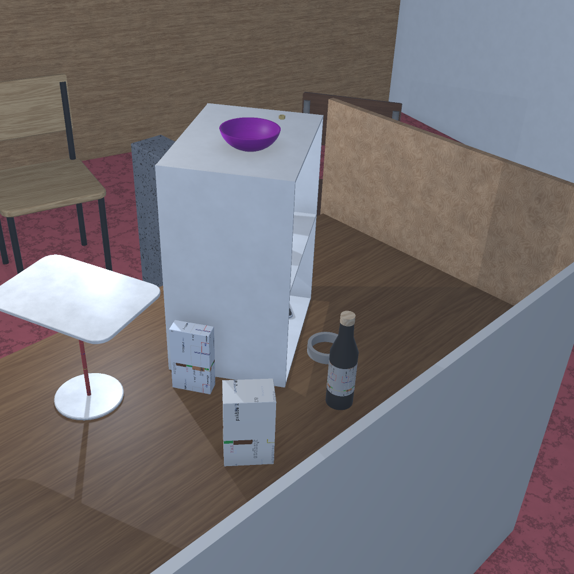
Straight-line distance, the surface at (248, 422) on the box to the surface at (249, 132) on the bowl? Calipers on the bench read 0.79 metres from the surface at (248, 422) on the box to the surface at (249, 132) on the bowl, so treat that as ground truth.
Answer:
0.79 metres
